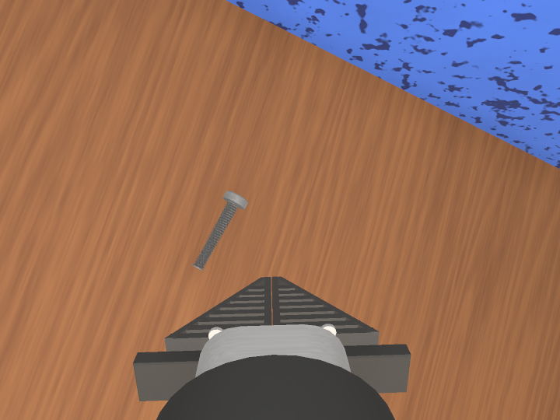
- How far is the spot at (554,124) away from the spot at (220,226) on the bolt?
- 30.3 centimetres
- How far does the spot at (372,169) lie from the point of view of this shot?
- 37.1 centimetres
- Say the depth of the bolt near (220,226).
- 31.4 centimetres
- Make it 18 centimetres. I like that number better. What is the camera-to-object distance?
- 31.4 centimetres
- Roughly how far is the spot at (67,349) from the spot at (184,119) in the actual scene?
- 18.6 centimetres
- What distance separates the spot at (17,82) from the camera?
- 28.4 centimetres
